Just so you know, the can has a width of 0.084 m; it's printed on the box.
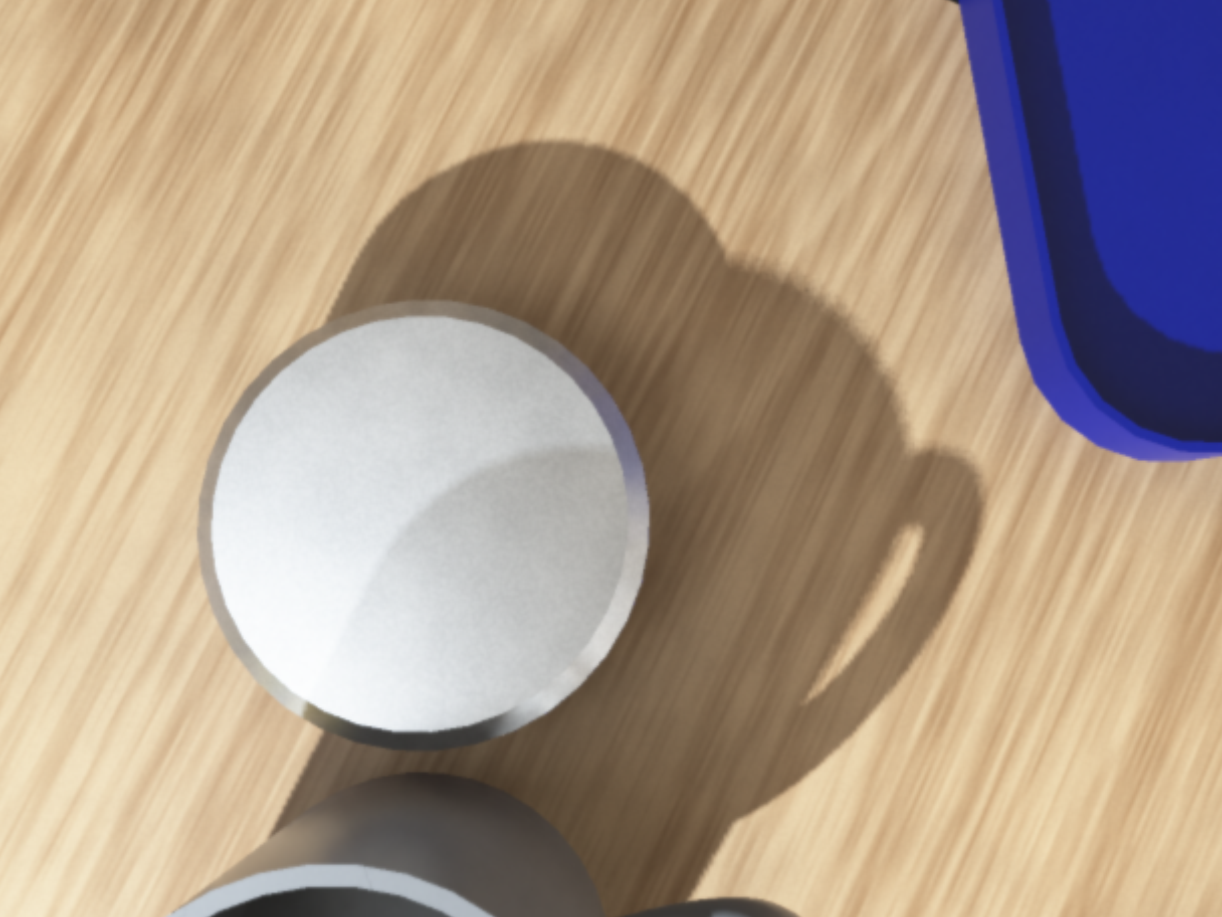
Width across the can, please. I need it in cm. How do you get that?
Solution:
Real size ≈ 8.4 cm (as stated)
No estimate is needed, so the answer is 8.4 cm.
